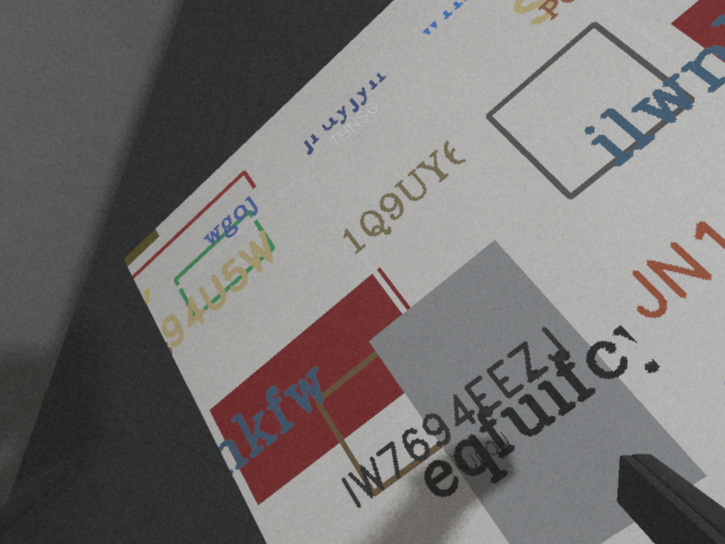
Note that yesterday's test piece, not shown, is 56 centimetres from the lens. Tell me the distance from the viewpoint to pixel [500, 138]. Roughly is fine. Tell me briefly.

The depth is 15 centimetres.

